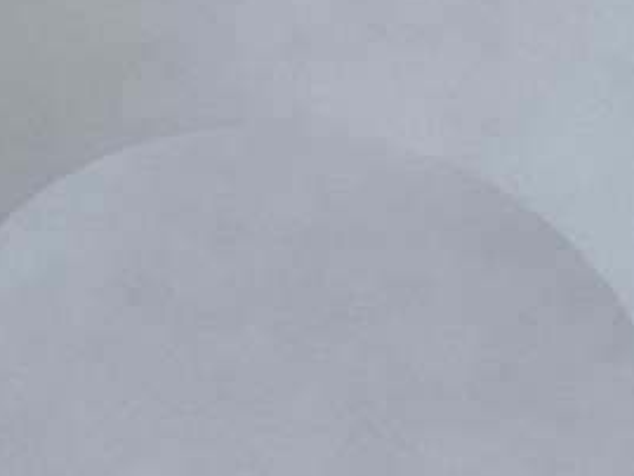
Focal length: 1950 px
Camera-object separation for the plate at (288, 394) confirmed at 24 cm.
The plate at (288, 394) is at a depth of 24 cm.
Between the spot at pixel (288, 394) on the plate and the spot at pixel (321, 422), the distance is 0.6 cm.
